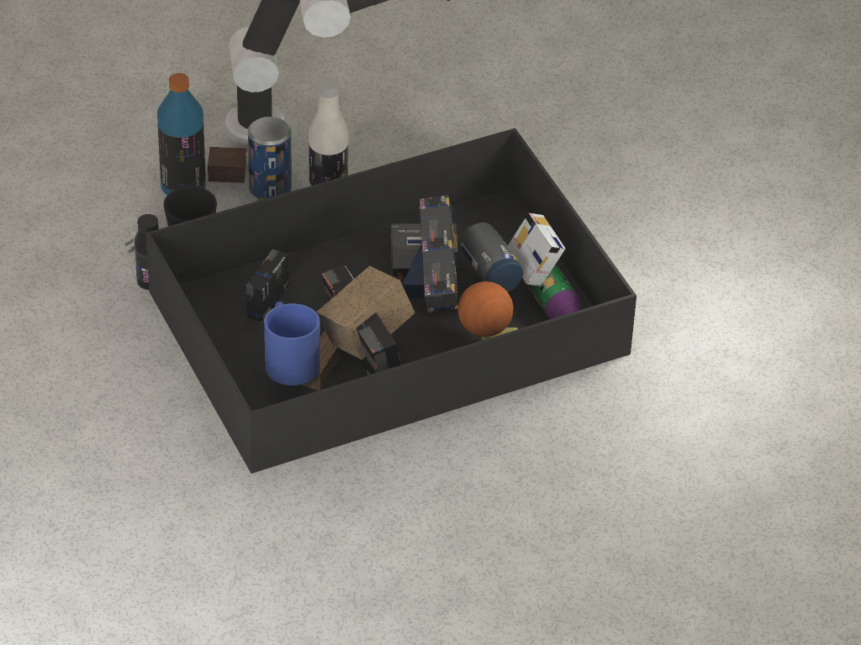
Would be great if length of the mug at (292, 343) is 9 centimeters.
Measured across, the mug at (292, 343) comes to 8 centimeters.
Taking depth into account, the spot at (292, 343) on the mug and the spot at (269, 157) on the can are 43 centimeters apart.
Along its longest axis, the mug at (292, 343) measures 12 centimeters.
